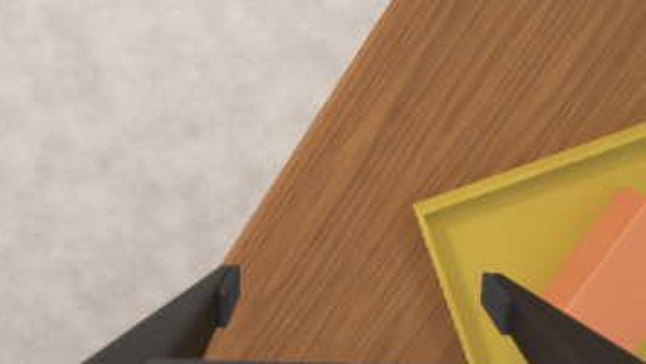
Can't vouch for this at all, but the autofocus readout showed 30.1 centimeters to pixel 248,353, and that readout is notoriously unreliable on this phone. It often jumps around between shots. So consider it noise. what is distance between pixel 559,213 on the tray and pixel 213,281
19 centimeters
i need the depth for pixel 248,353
28.4 centimeters
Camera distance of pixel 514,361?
27.8 centimeters
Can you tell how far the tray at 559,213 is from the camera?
26 centimeters
